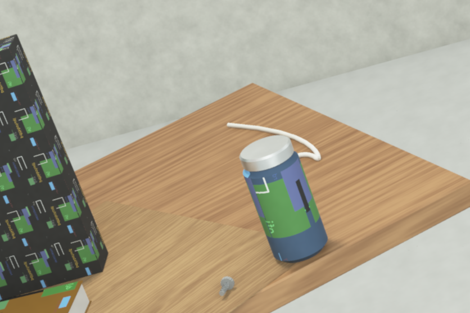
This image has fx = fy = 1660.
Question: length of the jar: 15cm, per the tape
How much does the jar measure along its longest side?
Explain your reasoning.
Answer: Real size: about 15.0 cm (as stated)
Answer: 15.0 cm
